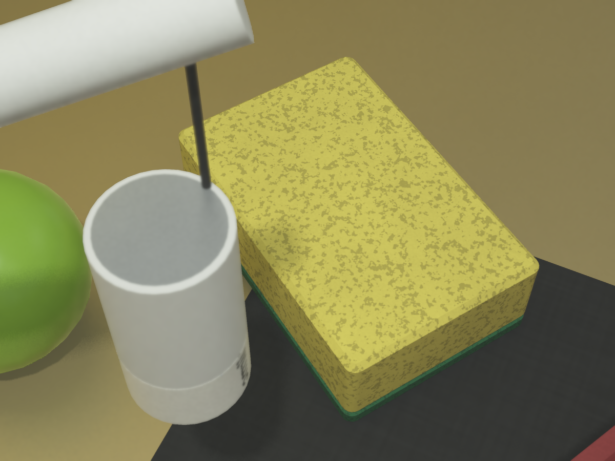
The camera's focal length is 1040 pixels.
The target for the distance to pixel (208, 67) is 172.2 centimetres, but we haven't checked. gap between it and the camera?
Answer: 42.6 centimetres
